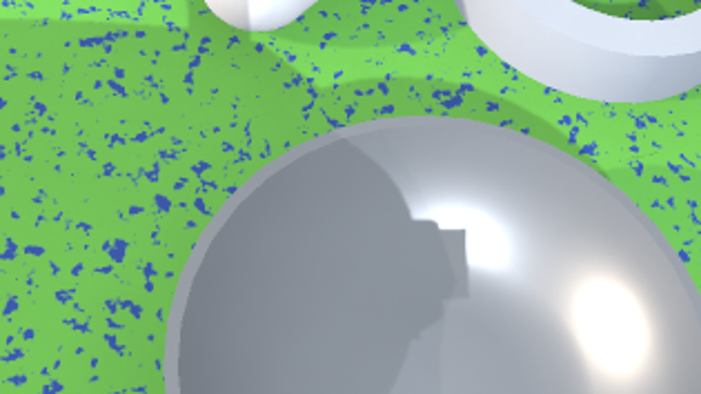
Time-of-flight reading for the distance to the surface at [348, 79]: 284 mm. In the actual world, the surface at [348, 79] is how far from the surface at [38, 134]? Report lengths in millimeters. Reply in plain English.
As the crow flies, the surface at [348, 79] to the surface at [38, 134] is 77 mm.
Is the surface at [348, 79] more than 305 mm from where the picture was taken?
No.
